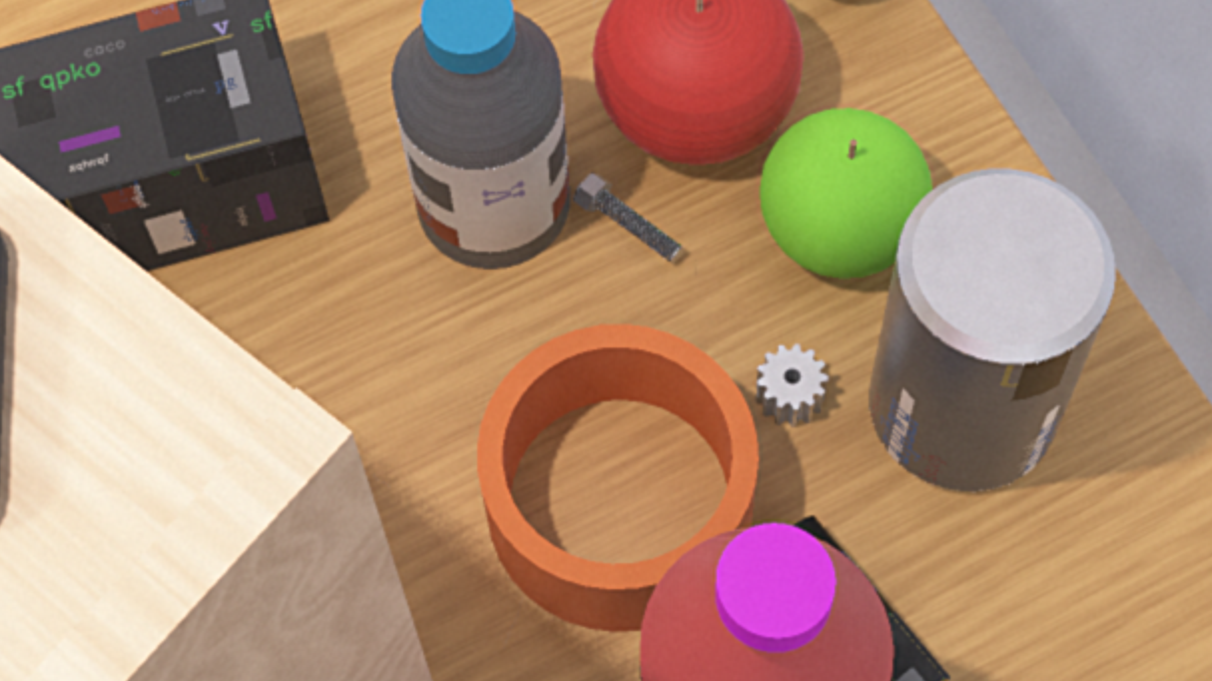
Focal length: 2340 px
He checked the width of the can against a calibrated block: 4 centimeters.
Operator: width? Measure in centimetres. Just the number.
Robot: 4
